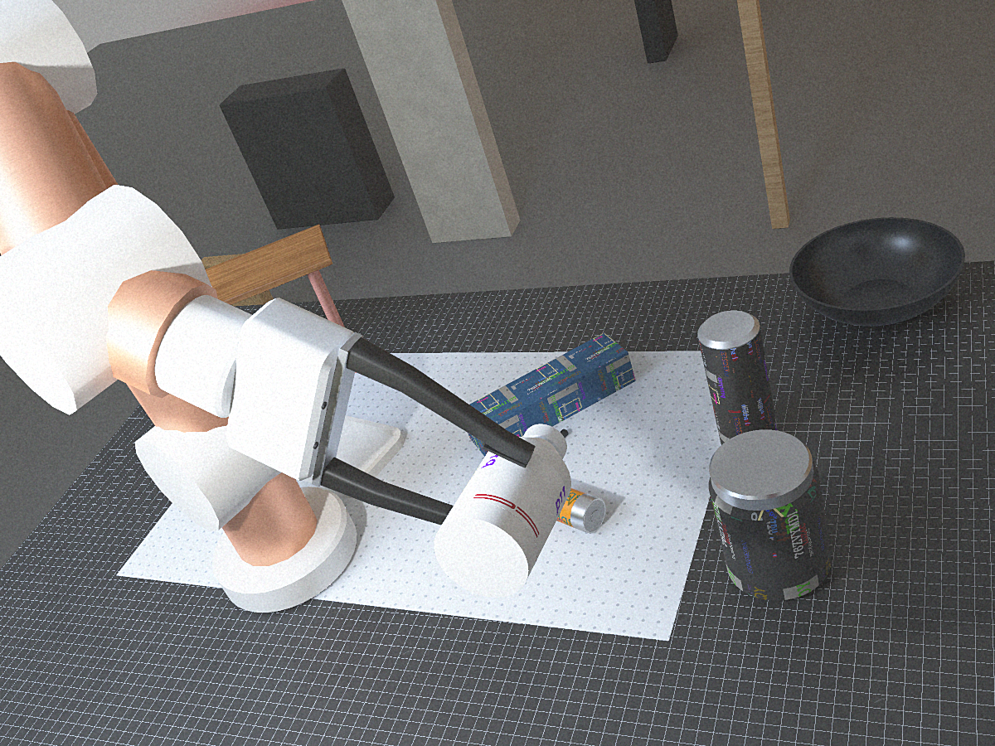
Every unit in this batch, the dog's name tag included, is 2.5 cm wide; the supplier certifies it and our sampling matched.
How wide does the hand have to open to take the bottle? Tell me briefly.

Close to 5.6 cm.

